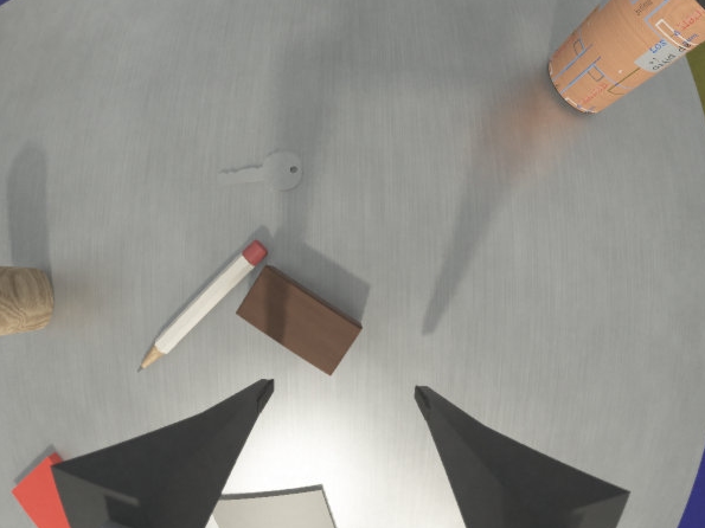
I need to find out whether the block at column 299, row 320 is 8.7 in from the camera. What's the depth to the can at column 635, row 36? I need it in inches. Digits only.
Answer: 4.6
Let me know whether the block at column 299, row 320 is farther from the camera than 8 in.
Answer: No.
